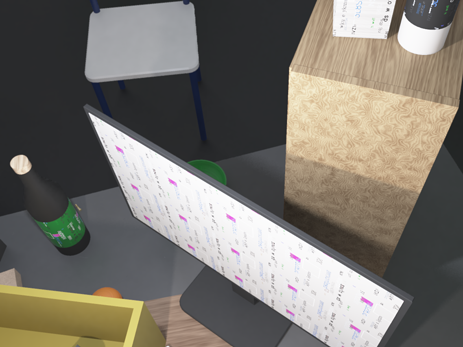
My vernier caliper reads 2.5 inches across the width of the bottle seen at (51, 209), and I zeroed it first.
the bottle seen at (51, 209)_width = 2.5 inches
